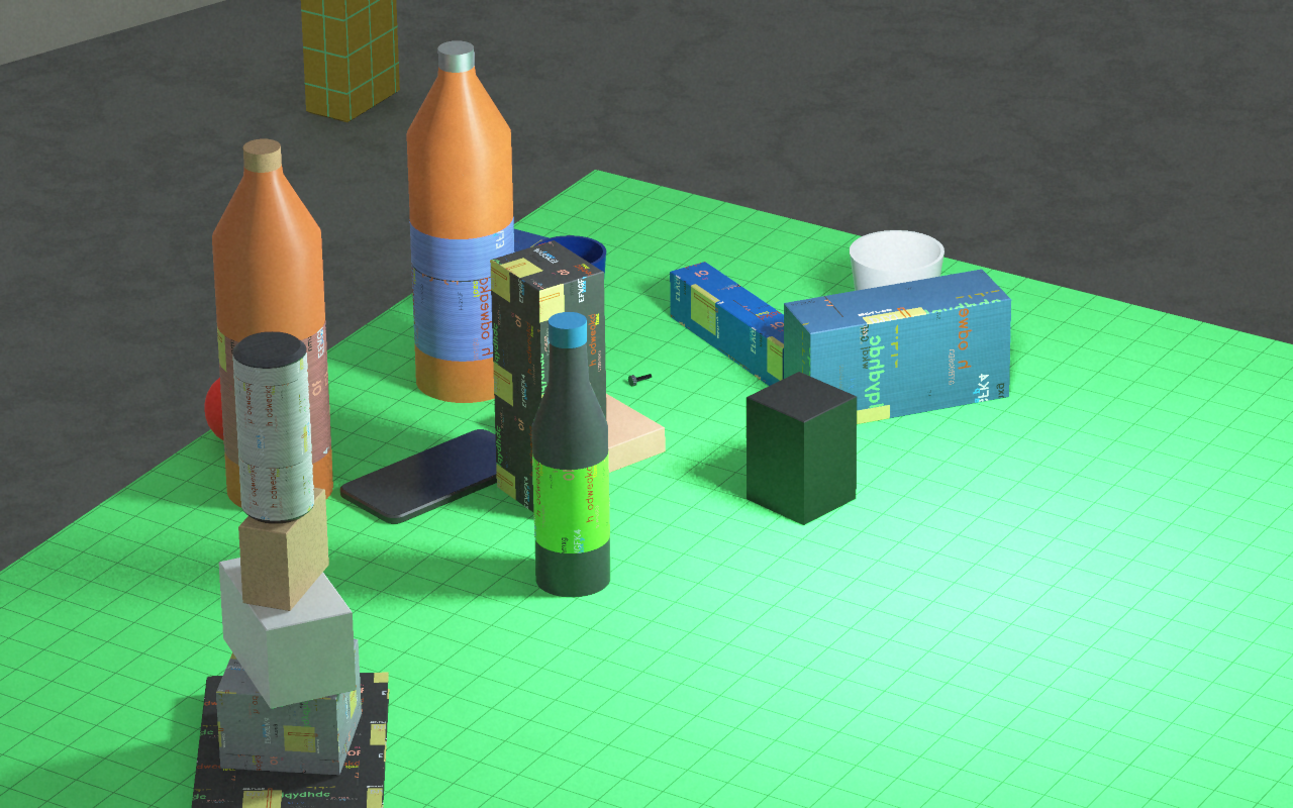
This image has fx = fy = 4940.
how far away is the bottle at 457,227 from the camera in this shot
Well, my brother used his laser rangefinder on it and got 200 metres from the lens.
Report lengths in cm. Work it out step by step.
200 metres can't be right, so I'll go by the picture.
True span ~ 31.8 cm
Edge pixels: (455, 40), (468, 402)
Apparent span = sqrt((468 - 455)**2 + (402 - 40)**2) = 362 px
Distance = focal length * true span / apparent span = 4940 * 31.8 / 362 = 434.0 cm
